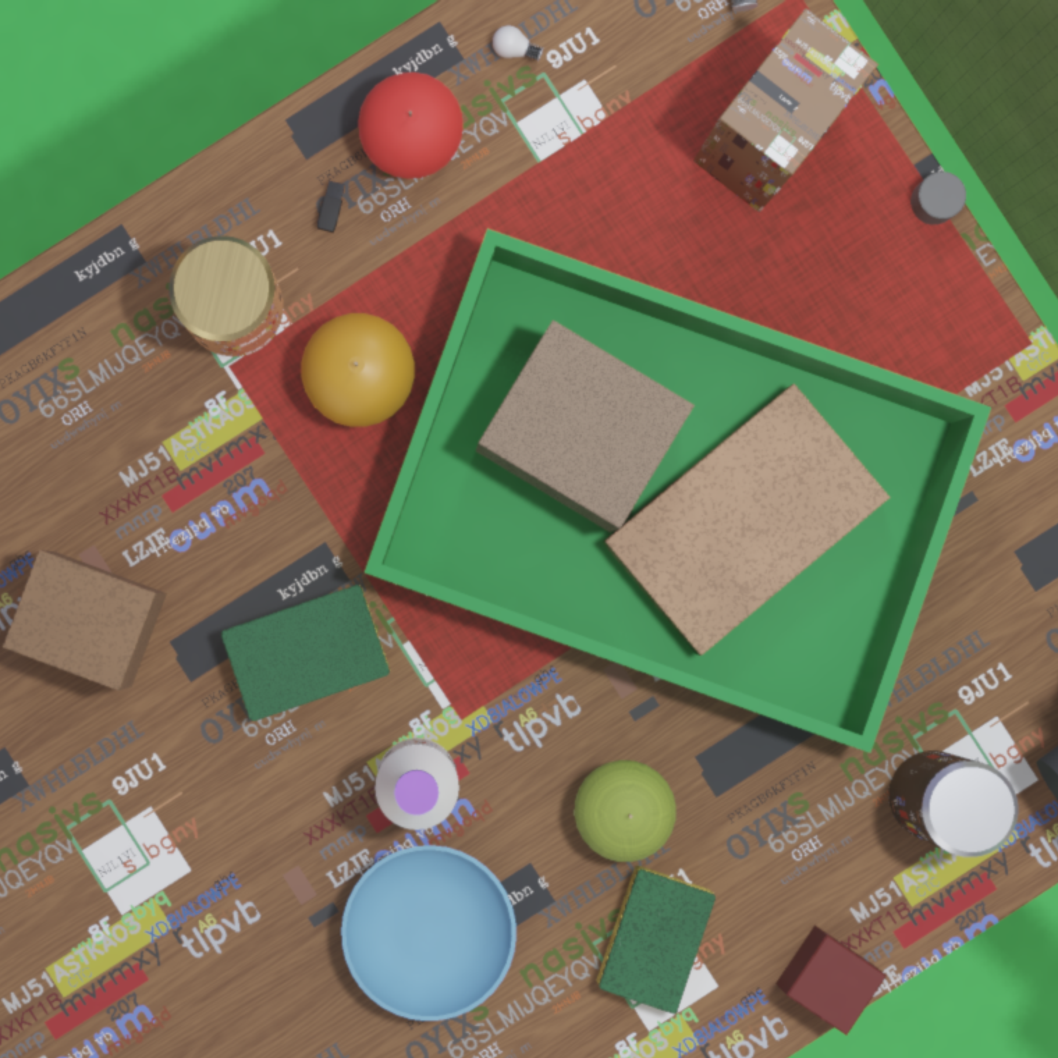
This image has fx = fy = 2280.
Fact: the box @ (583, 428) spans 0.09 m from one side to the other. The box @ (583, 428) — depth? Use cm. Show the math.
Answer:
True size = 9.0 cm (given)
Edges: (514, 385), (654, 469)
Size in the image = √((654 - 514)² + (469 - 385)²) = 163 px
Depth = focal length · true size / size in the image = 2280 · 9.0 / 163 = 125.9 cm
